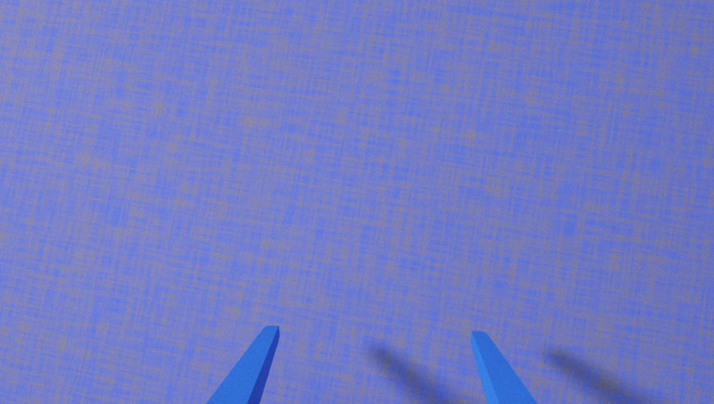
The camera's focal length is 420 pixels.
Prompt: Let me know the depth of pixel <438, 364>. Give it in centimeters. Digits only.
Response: 16.7

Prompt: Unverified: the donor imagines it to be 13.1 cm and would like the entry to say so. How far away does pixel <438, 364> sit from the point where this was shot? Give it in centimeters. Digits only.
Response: 16.7

